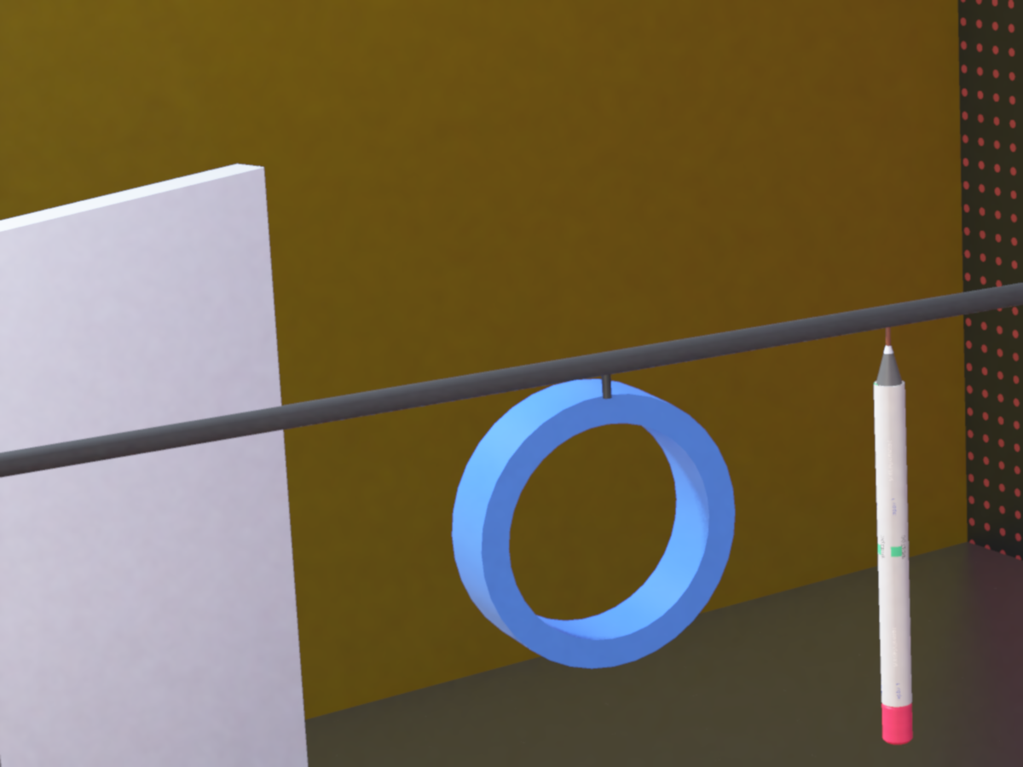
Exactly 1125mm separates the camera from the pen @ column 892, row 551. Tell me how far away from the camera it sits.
1125mm.

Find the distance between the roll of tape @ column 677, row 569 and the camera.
1107mm.

